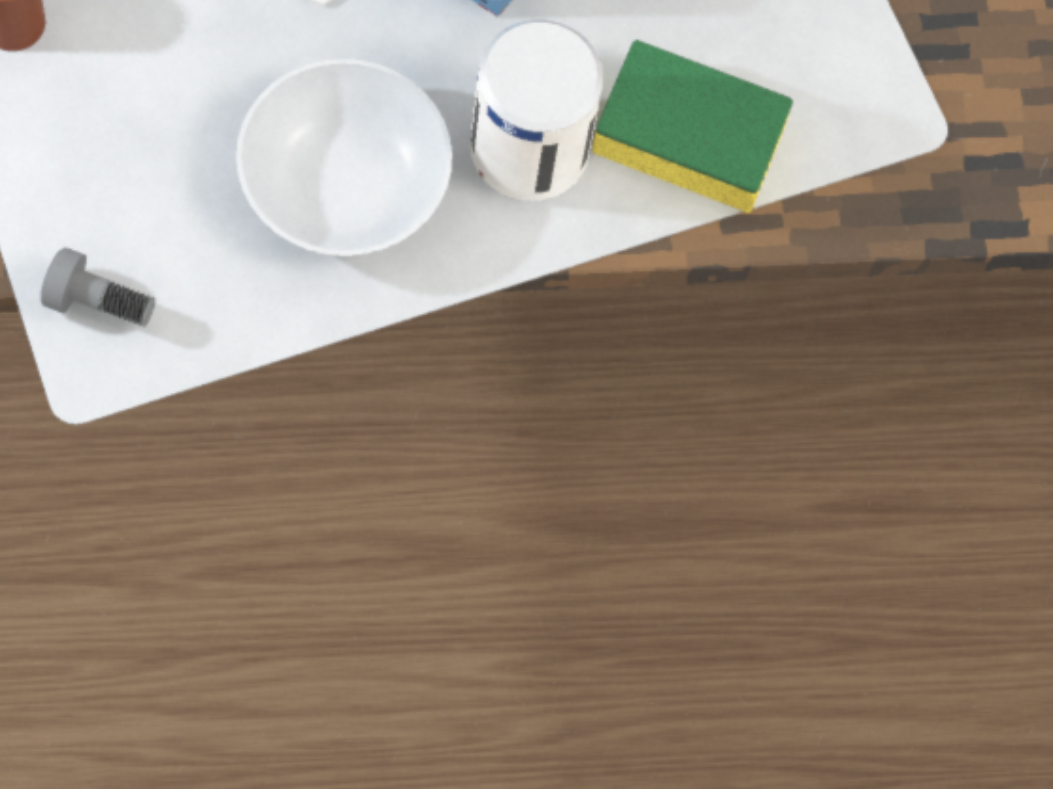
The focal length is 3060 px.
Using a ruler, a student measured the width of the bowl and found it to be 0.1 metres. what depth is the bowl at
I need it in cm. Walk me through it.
Actual span = 10.0 cm (from the question)
Opposite edges: (271, 84), (416, 229)
Span in the image = √((416 - 271)² + (229 - 84)²) = 205 px
Depth = focal length · actual span / span in the image = 3060 · 10.0 / 205 = 149.3 cm
